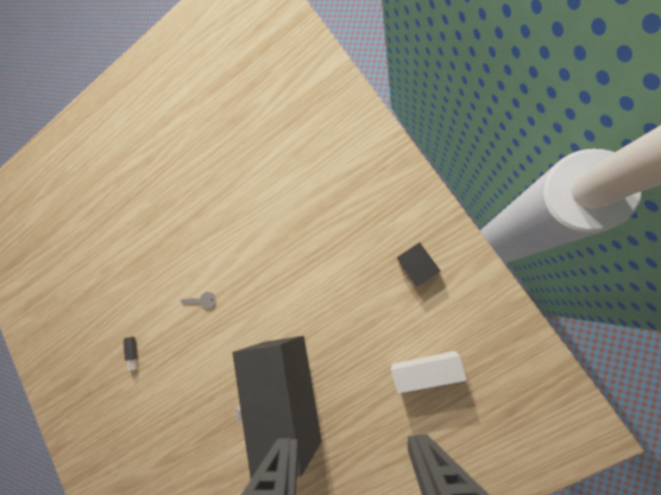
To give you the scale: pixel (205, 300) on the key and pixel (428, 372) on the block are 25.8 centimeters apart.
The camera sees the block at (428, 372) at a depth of 30.3 centimeters.
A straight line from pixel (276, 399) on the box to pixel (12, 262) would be 46.2 centimeters long.
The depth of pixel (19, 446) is 115.5 centimeters.
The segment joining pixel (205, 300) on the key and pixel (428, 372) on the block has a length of 25.8 centimeters.
